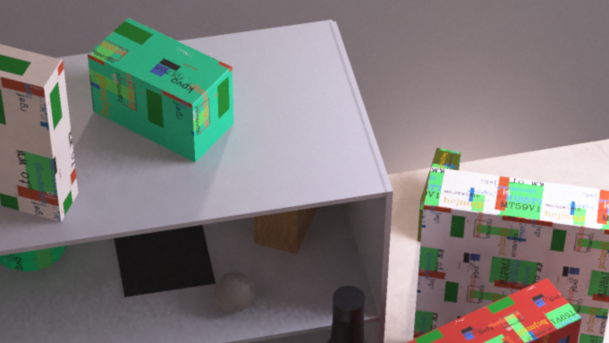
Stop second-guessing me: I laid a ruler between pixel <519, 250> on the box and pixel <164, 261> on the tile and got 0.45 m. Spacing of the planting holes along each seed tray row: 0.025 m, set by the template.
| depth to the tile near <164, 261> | 2.45 m |
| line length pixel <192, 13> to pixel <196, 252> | 1.94 m |
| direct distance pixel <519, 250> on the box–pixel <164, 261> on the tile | 0.45 m |
